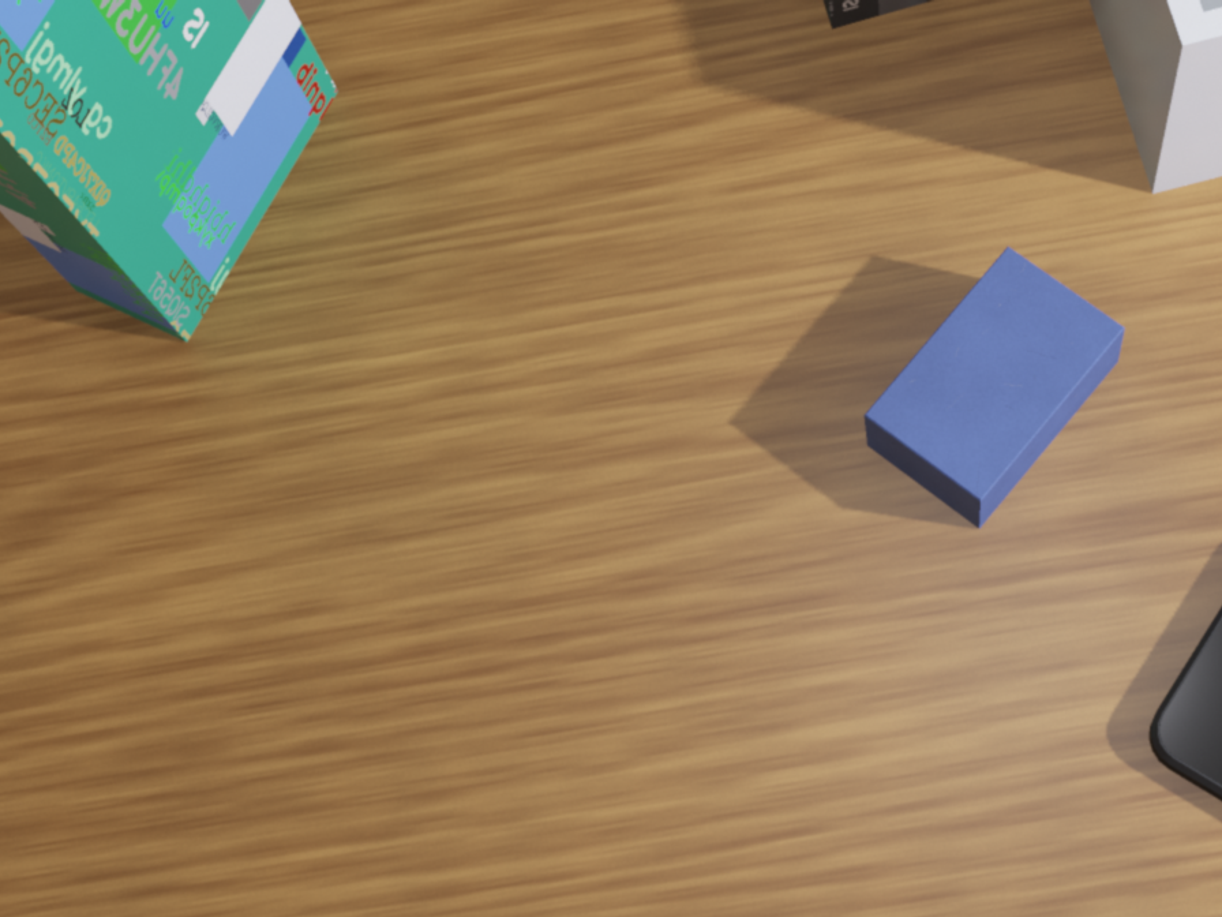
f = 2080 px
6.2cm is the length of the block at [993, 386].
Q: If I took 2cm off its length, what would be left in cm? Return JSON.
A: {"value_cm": 4.2}
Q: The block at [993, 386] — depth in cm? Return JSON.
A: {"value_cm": 52.4}
